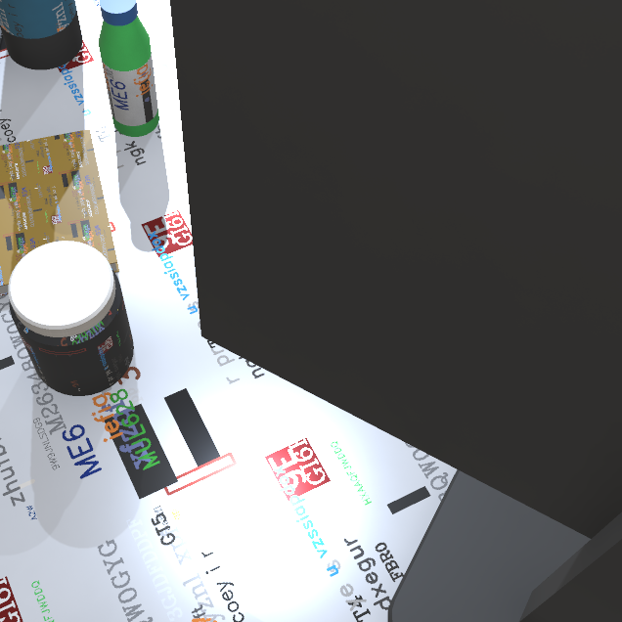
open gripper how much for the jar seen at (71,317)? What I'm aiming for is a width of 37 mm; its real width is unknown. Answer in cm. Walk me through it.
Depth ~ 65.7 cm
Edge pixels: (21, 335), (123, 301)
Apparent size = sqrt((123 - 21)**2 + (335 - 301)**2) = 108 px
Focal length ~ 910 px
Physical size = depth * apparent size / focal length = 65.7 * 108 / 910 = 7.8 cm
